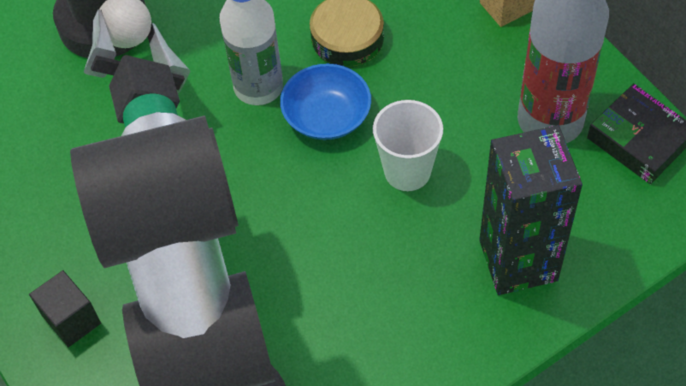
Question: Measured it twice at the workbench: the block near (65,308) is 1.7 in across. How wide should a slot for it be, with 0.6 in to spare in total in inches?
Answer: It works out to 2.3 in.

